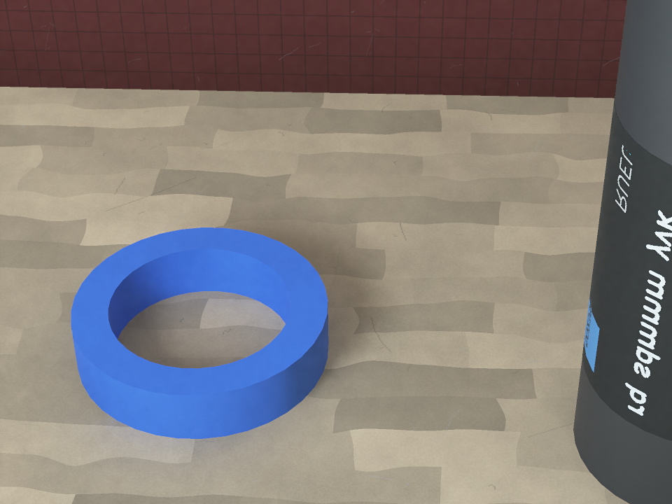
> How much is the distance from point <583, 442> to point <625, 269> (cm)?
approx. 9.6 centimetres
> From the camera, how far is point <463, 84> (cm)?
approx. 109.9 centimetres
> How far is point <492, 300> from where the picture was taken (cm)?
approx. 66.3 centimetres
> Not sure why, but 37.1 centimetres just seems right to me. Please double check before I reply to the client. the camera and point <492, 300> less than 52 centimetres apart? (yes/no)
no
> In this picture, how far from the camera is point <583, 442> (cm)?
approx. 58.2 centimetres
